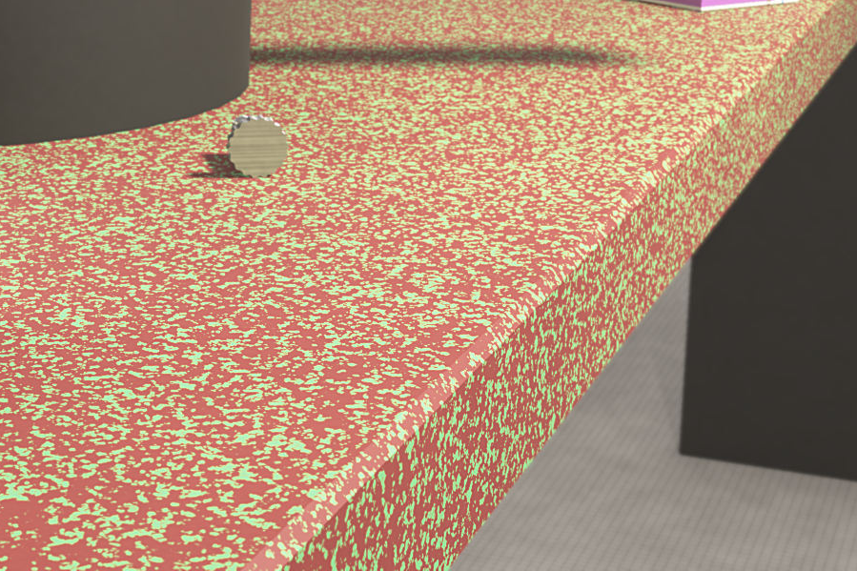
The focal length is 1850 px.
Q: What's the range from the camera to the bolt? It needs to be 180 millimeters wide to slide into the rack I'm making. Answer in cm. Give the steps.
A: Physical size ≈ 1.2 cm
Edges: (226, 147), (288, 144)
Apparent size = sqrt((288 - 226)^2 + (147 - 144)^2) = 62 px
Depth = focal length * physical size / apparent size = 1850 * 1.2 / 62 = 35.8 cm
